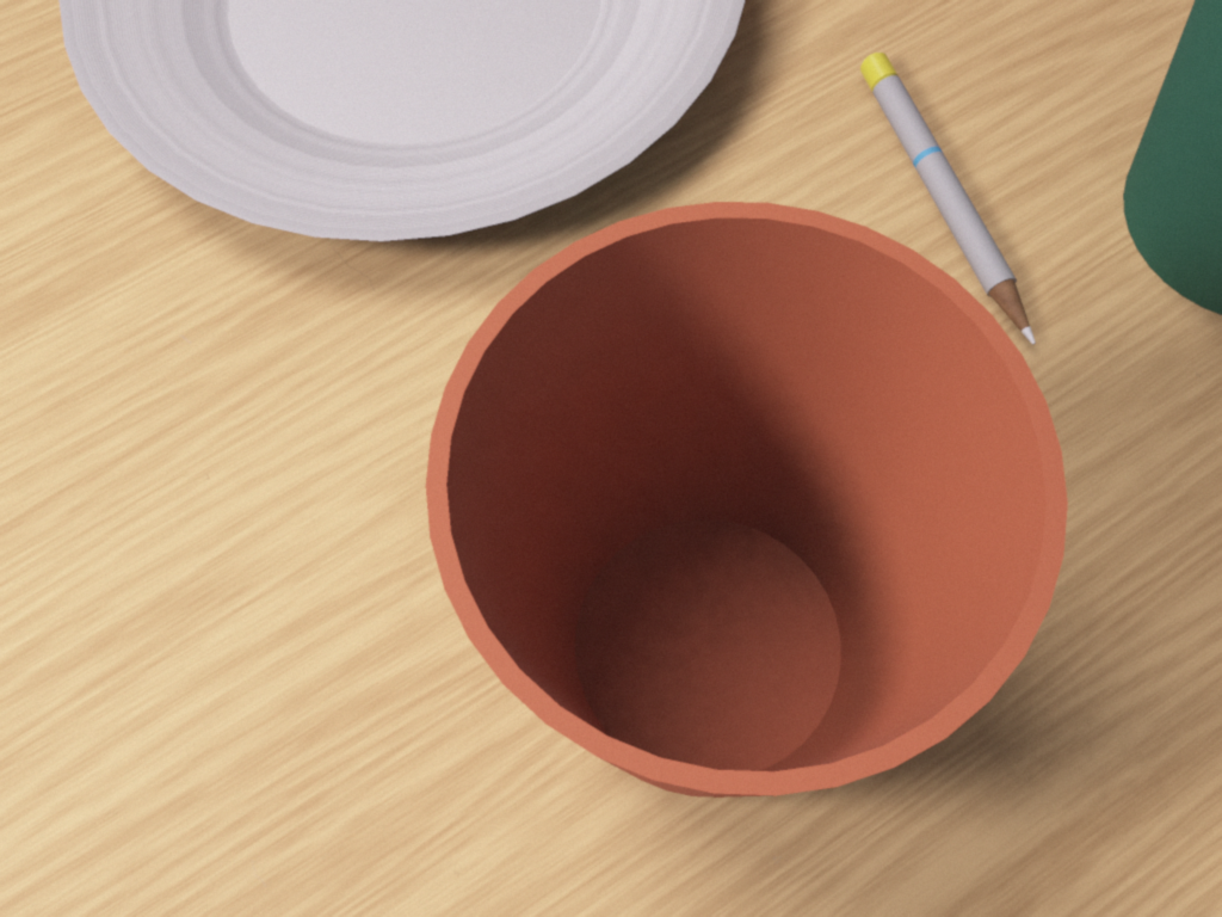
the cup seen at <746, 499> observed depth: 26.9 centimetres
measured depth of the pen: 30.9 centimetres
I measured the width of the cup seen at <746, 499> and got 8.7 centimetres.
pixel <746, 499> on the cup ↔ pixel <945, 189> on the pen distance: 9.8 centimetres
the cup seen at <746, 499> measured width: 8.7 centimetres
